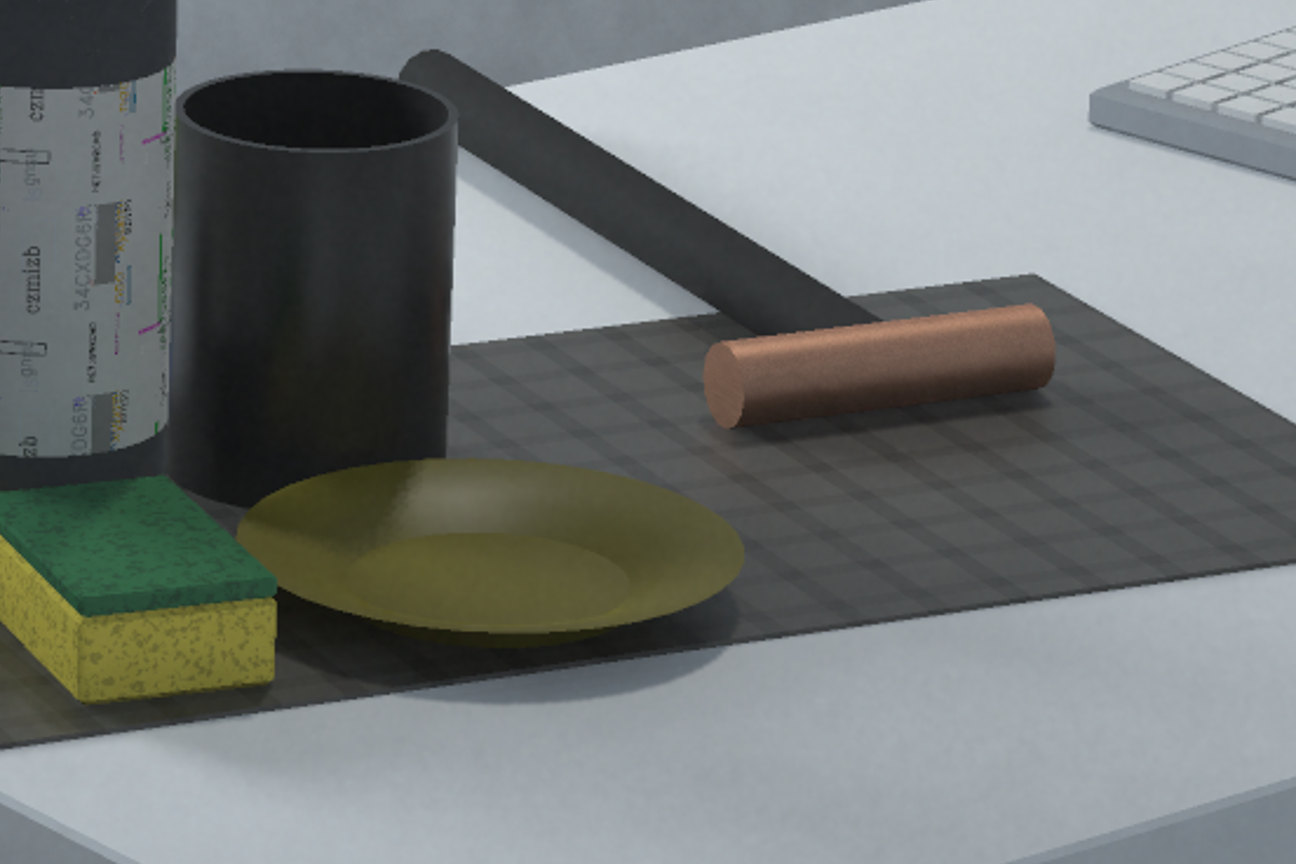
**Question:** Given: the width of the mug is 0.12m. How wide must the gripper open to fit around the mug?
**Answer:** 0.12m wide.

